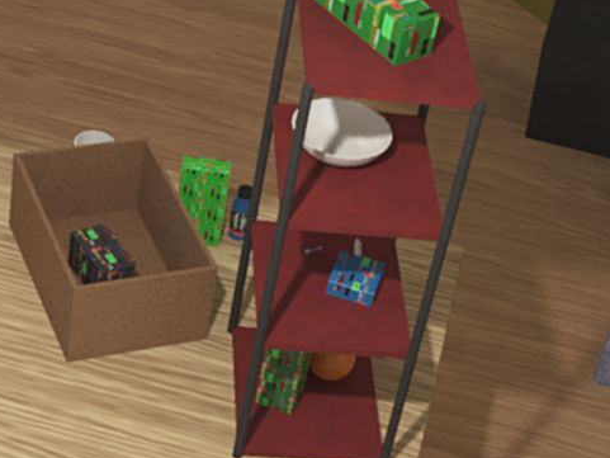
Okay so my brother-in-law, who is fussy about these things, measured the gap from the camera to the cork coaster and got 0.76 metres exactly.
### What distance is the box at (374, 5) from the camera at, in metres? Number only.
2.53

